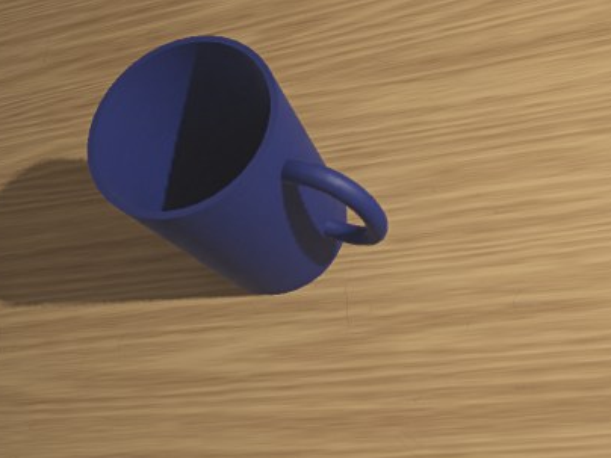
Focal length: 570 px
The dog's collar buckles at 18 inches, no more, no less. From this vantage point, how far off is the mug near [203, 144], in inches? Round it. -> 12
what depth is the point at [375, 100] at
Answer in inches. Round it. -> 13
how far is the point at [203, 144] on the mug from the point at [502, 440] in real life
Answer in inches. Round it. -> 8
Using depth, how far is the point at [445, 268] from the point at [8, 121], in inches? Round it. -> 13
